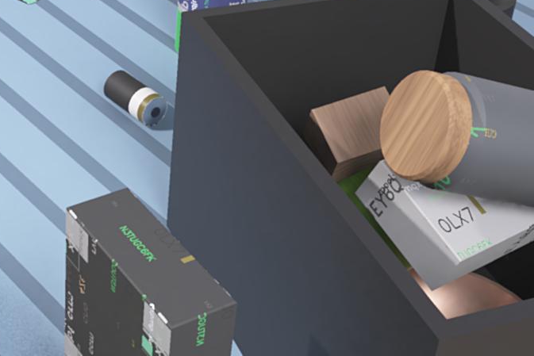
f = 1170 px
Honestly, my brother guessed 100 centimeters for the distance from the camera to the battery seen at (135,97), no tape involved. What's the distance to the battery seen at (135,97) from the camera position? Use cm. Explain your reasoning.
Actual span ≈ 2.5 cm
Edge pixels: (126, 110), (144, 84)
Span in the image = √((144 - 126)² + (110 - 84)²) = 32 px
Depth = focal length · actual span / span in the image = 1170 · 2.5 / 32 = 91.4 cm
